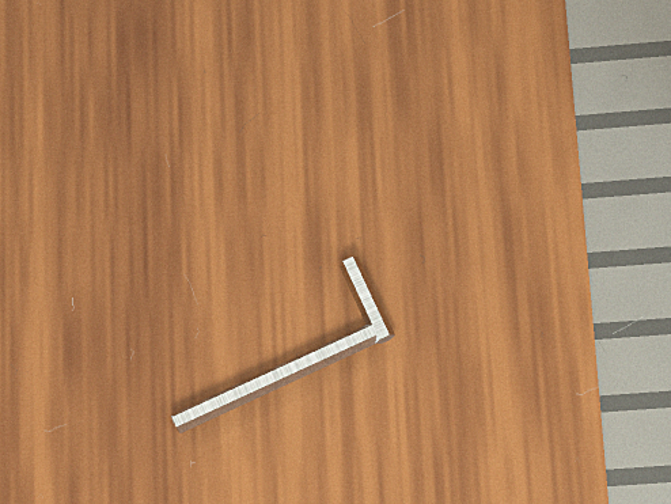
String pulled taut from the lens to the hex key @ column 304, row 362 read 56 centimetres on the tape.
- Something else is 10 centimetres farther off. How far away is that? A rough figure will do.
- 66 centimetres
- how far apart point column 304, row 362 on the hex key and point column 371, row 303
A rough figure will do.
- 3 centimetres
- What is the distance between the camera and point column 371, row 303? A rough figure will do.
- 56 centimetres
